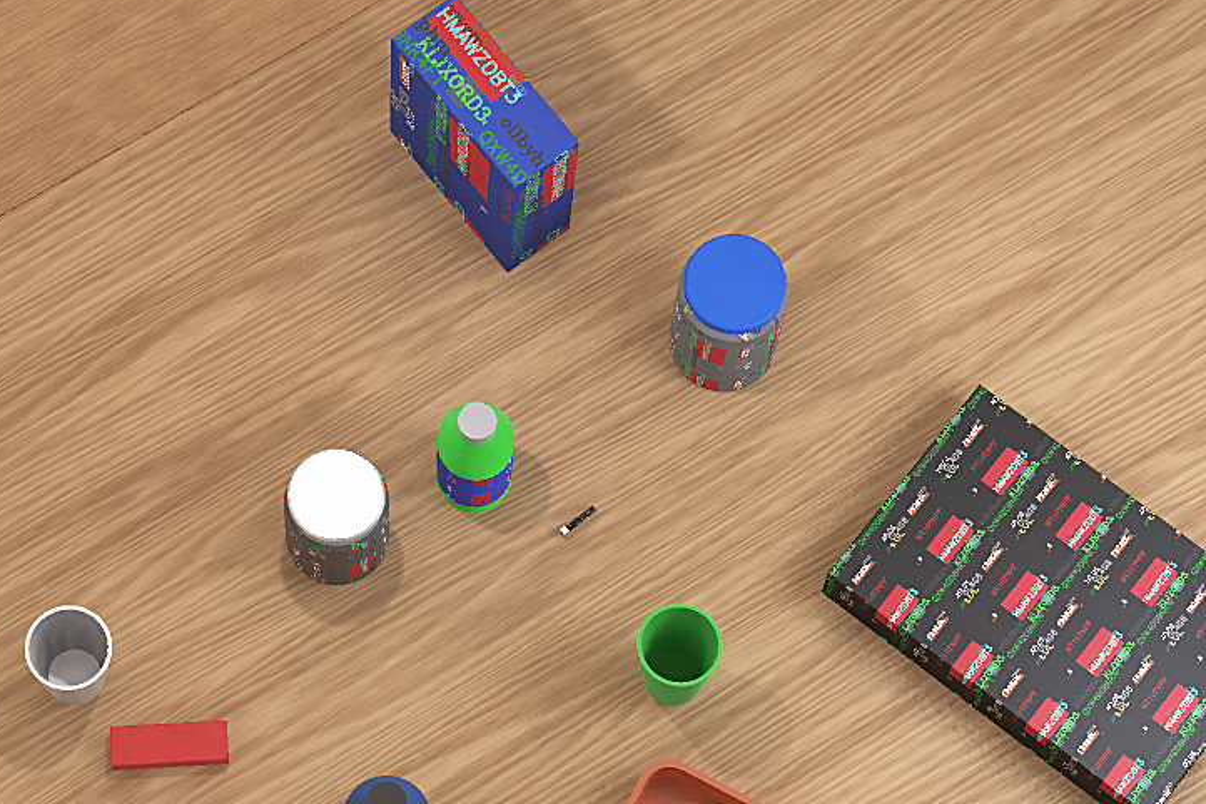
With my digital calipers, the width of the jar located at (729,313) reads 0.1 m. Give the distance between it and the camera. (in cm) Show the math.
Real span = 10.0 cm (given)
Edge pixels: (676, 299), (781, 326)
Span in pixels = √((781 - 676)² + (326 - 299)²) = 108 px
Focal length ≈ 4690 px
Distance from the camera = focal length · real span / span in pixels = 4690 · 10.0 / 108 = 434.3 cm
